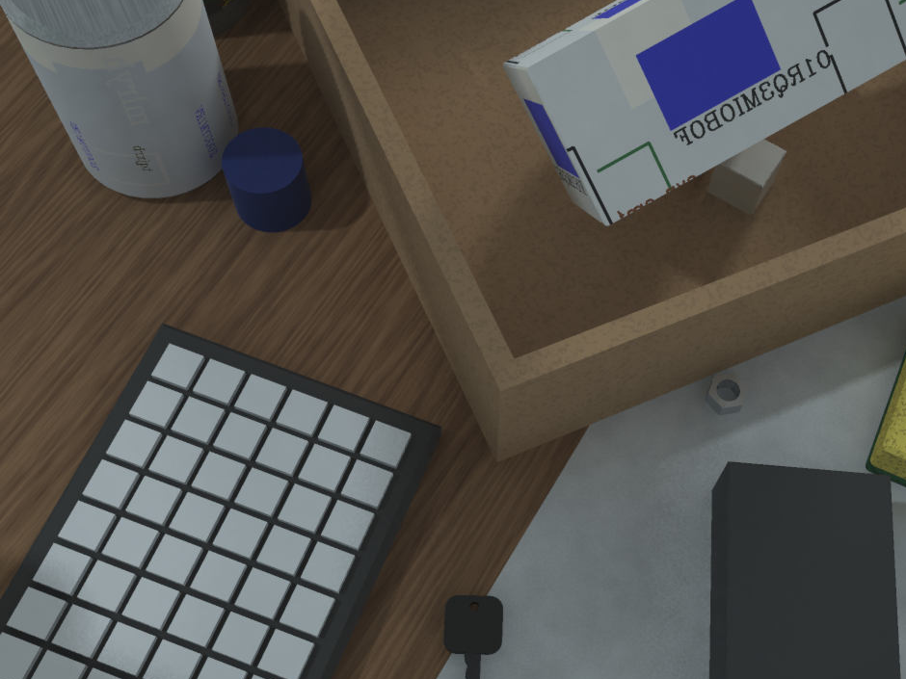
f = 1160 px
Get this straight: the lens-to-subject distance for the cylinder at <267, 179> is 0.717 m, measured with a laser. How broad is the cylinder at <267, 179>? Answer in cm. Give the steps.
Distance = 71.7 cm (as stated)
Edge pixels: (231, 192), (305, 167)
Apparent span = √((305 - 231)² + (192 - 167)²) = 78 px
Actual span = distance · apparent span / focal length = 71.7 · 78 / 1160 = 4.8 cm
